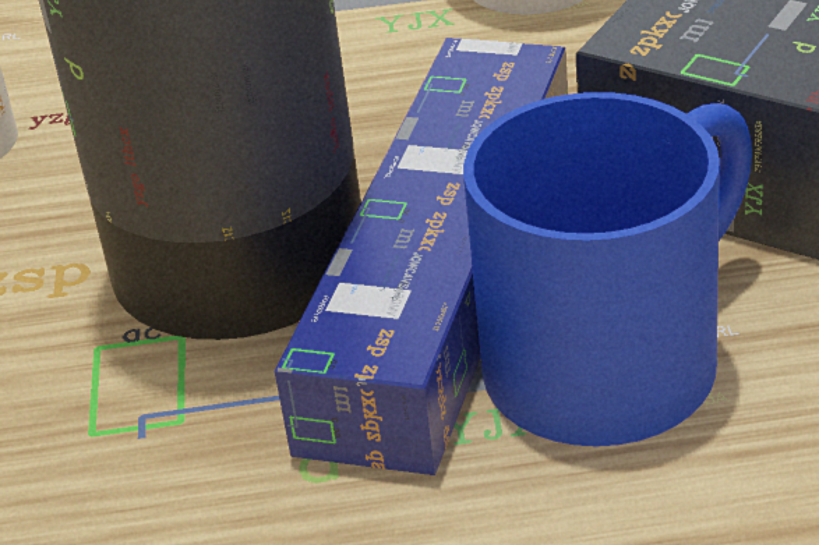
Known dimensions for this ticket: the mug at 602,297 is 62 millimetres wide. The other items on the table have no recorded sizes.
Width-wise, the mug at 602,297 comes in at 62 millimetres.
